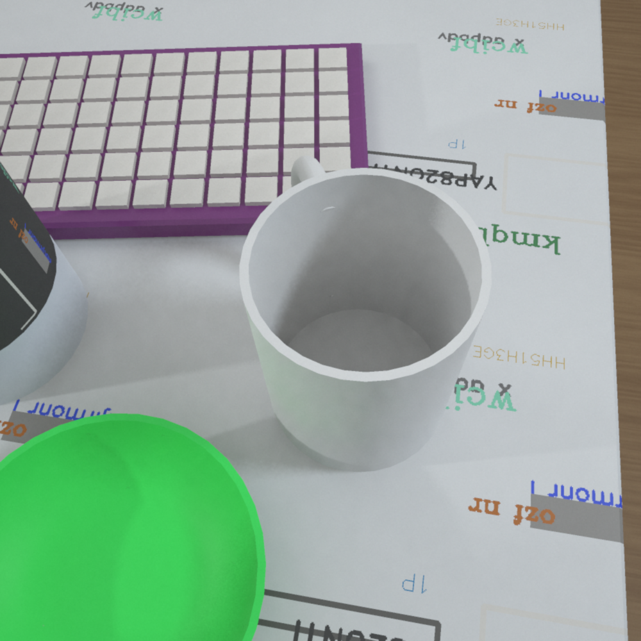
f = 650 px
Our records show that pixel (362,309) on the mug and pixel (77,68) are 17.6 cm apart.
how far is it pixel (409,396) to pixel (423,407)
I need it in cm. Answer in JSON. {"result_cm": 1.6}
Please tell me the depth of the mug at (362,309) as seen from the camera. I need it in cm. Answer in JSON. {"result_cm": 24.4}
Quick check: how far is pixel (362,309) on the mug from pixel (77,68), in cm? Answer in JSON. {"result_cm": 17.6}
